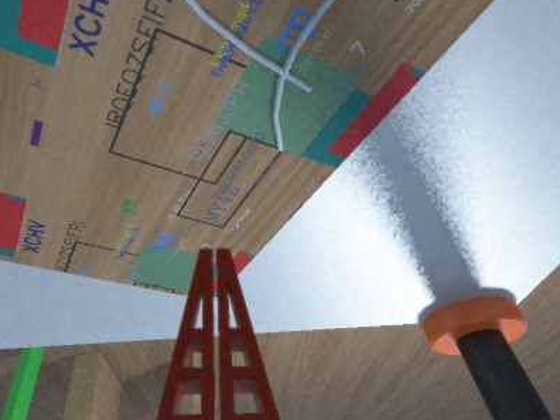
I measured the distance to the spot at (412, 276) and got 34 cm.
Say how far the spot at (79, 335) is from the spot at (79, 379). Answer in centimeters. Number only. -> 155.3
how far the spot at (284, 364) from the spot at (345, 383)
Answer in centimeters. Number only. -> 51.6
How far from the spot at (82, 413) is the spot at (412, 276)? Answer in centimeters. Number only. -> 168
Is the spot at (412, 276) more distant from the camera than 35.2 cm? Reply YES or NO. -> NO
